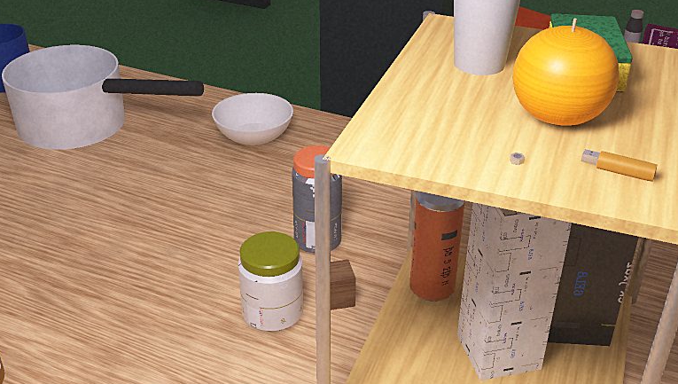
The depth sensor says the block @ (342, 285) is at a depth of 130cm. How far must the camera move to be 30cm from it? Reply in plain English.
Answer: It works out to 100cm.
